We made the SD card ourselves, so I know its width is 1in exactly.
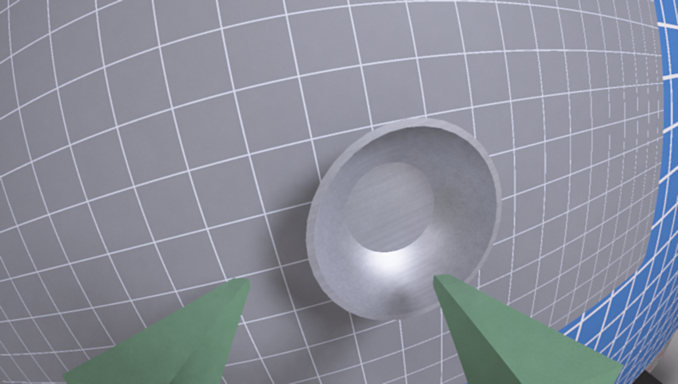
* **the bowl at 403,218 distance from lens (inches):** 6
